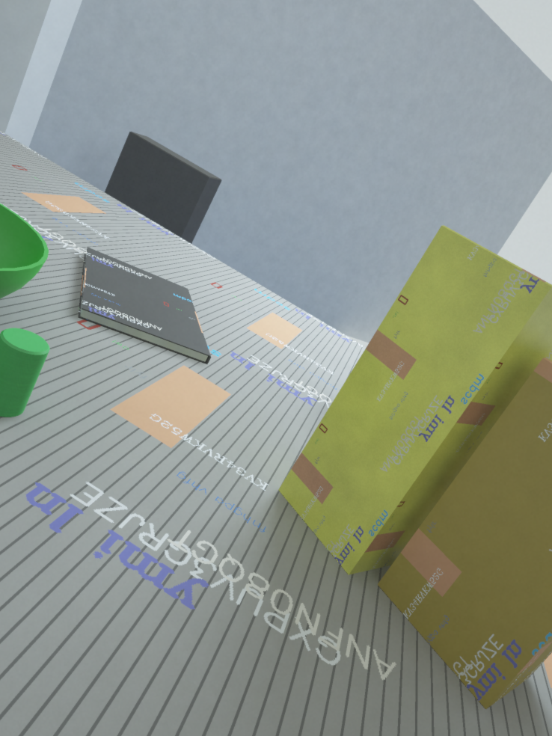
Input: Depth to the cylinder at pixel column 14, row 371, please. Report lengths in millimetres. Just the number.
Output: 320
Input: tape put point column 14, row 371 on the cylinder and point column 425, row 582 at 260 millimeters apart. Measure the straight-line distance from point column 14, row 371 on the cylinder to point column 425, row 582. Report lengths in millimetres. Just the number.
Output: 260
